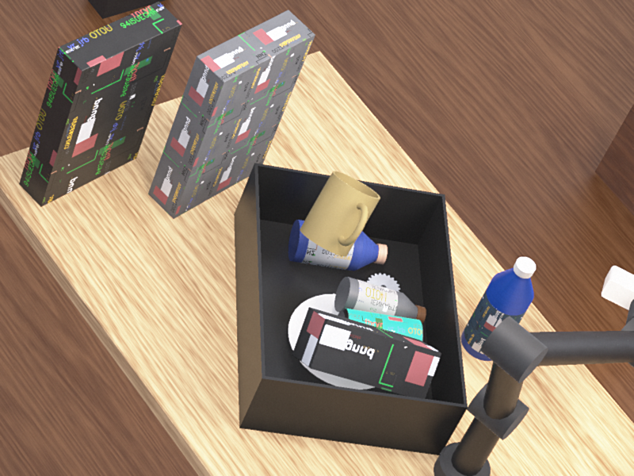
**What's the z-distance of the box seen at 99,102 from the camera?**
around 318 cm

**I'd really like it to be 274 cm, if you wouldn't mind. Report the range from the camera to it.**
around 318 cm

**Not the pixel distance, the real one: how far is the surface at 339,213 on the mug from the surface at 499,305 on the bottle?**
around 27 cm

